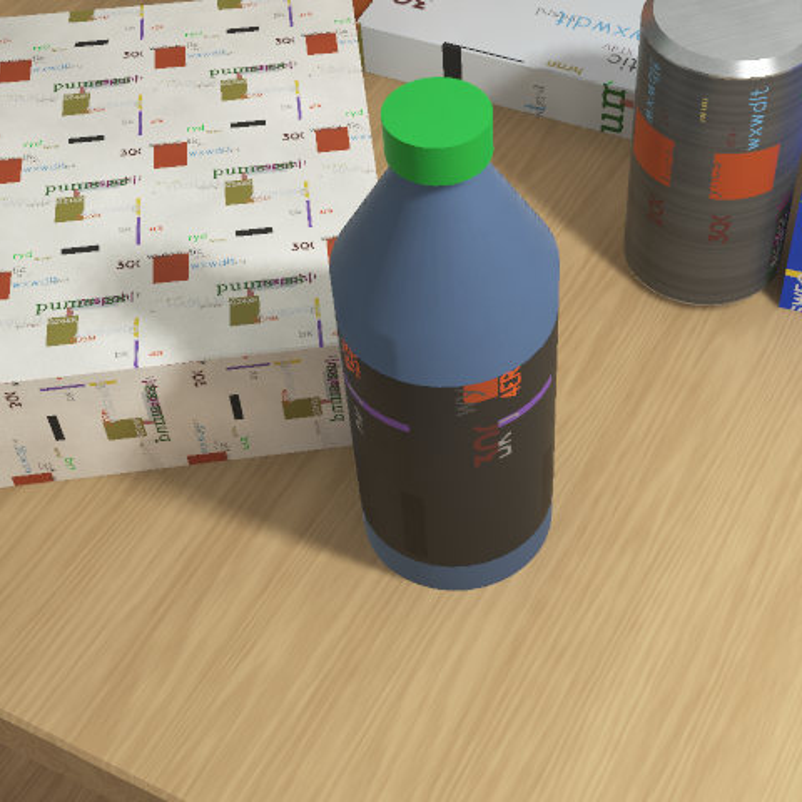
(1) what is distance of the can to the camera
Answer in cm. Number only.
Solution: 52.8
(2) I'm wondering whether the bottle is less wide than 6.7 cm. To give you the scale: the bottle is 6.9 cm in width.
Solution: no
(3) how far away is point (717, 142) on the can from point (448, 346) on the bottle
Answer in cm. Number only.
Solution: 17.6
